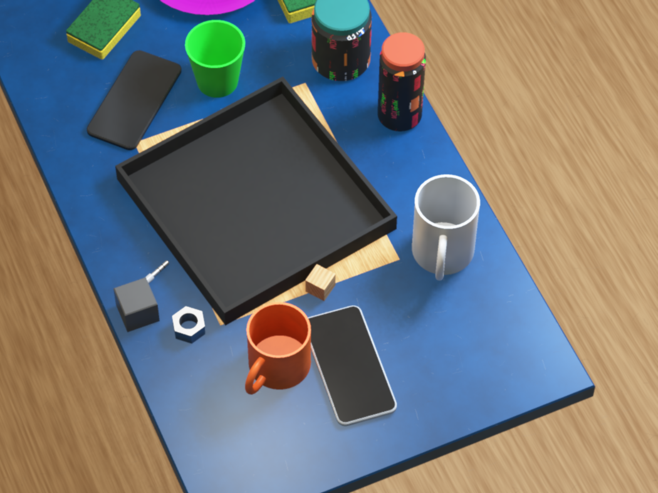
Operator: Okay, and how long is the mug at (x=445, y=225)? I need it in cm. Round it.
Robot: approx. 14 cm
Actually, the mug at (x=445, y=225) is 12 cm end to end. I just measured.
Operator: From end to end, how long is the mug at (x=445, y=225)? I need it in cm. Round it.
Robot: 12 cm
